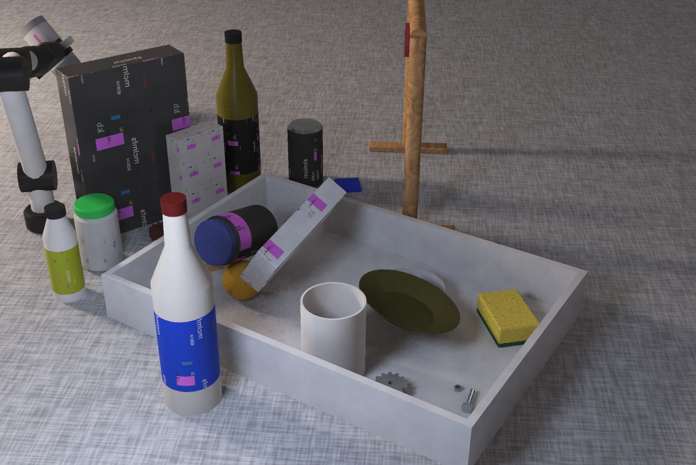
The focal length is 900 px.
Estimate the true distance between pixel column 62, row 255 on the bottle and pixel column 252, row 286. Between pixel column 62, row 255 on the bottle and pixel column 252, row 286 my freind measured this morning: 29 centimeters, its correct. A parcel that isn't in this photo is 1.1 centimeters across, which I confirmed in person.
29 centimeters
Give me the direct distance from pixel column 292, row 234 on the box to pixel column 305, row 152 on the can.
roughly 38.3 centimeters
